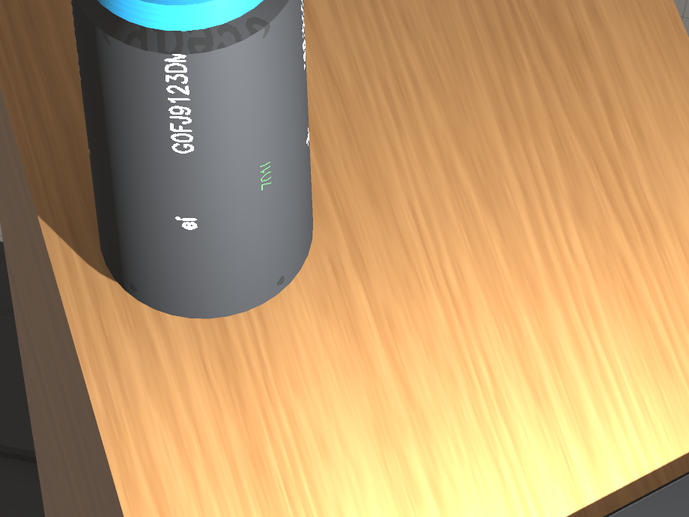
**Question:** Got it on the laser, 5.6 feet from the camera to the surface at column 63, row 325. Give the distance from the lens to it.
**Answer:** 5.6 feet

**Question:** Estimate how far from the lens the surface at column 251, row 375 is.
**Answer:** 5.4 feet

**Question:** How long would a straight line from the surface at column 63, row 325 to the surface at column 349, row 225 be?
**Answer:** 0.4 feet

